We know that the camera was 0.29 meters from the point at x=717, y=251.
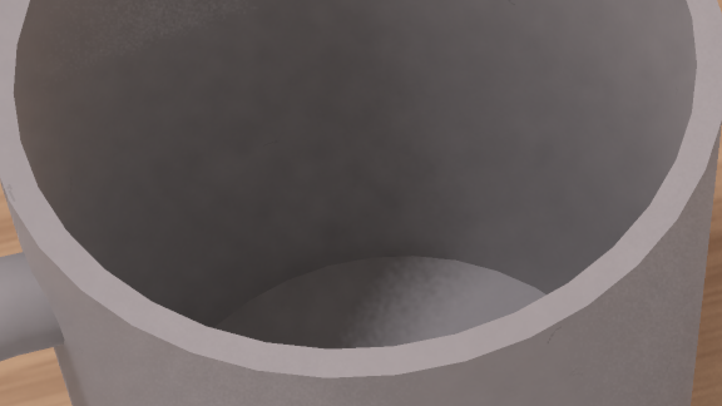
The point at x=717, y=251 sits 0.29 meters from the camera.
